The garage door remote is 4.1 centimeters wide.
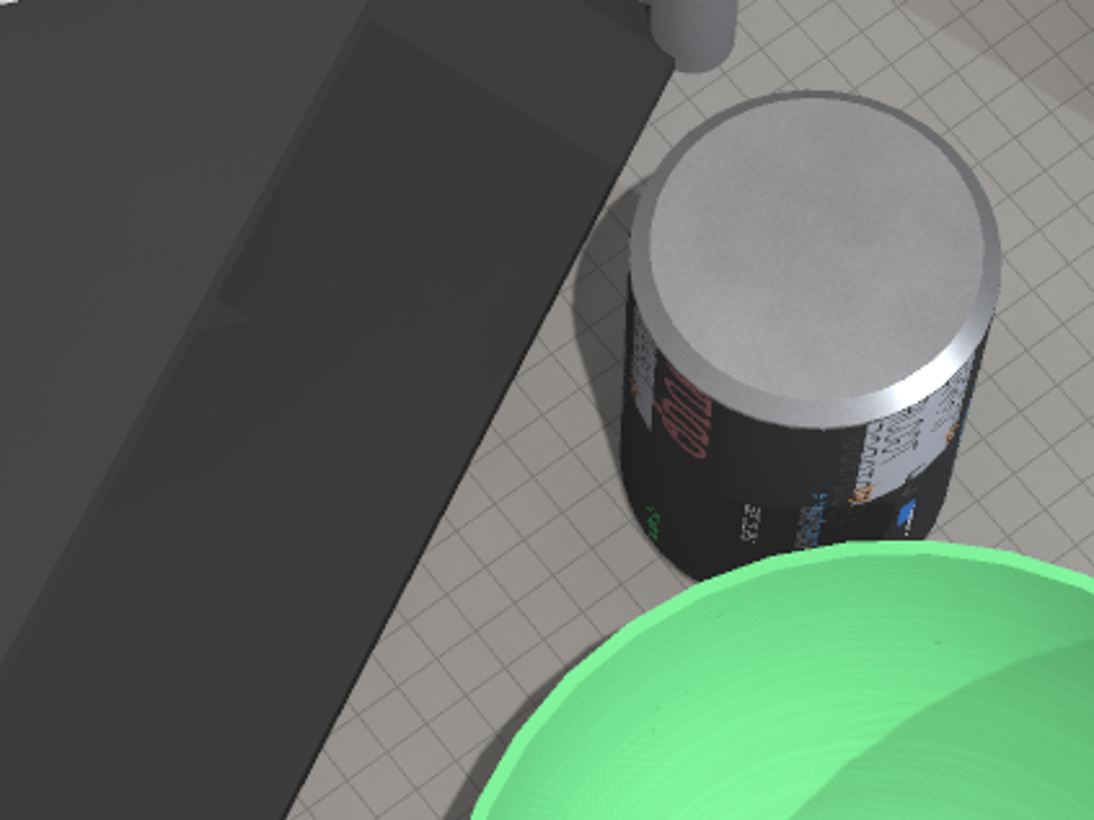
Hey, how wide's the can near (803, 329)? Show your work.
Depth ~ 74.9 cm
Edges: (627, 329), (984, 346)
Size in pixels = sqrt((984 - 627)**2 + (346 - 329)**2) = 357 px
Focal length ~ 3790 px
Physical size = depth * size in pixels / focal length = 74.9 * 357 / 3790 = 7.1 cm
